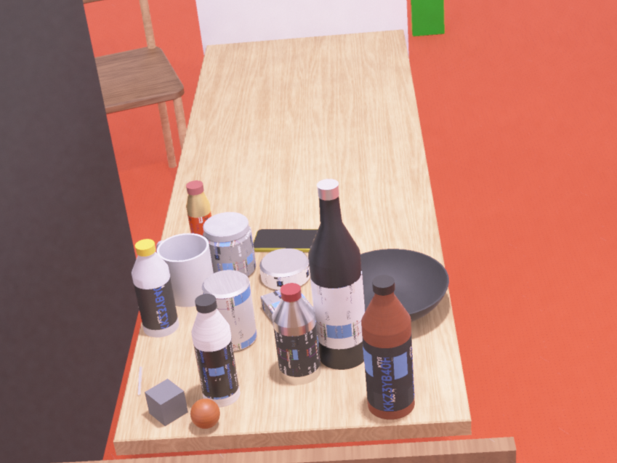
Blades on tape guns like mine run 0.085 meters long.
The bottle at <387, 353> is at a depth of 1.47 meters.
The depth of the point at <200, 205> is 1.89 meters.
